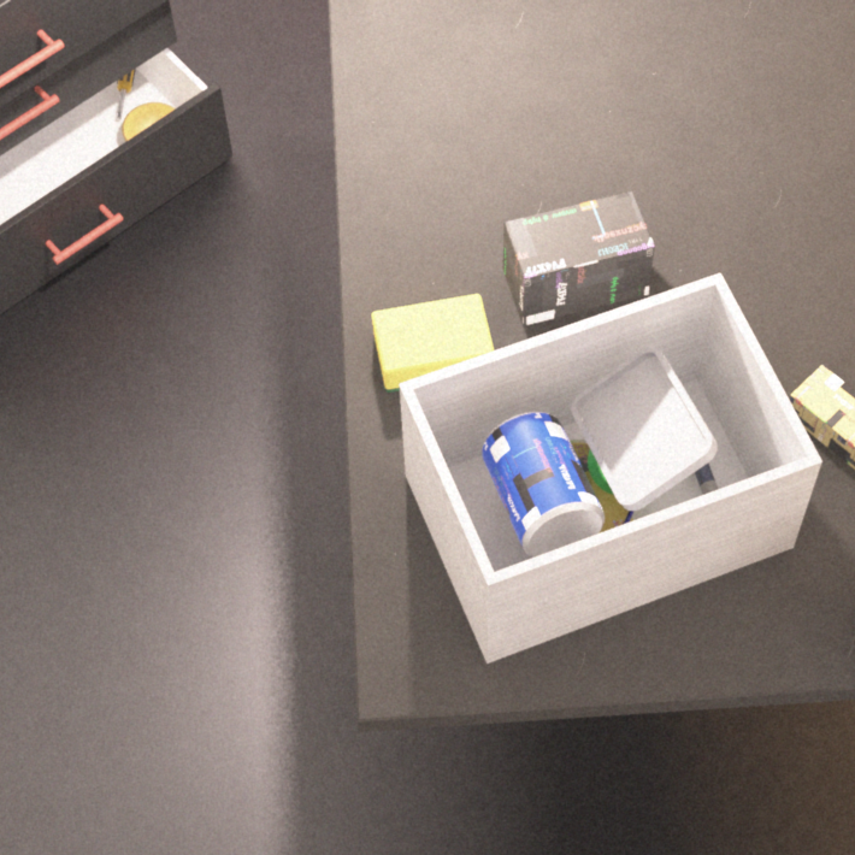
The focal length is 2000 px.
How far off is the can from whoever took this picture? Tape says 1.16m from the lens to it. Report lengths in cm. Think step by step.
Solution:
Depth = 116.0 cm, as given
No estimate is needed, so the answer is 116.0 cm.
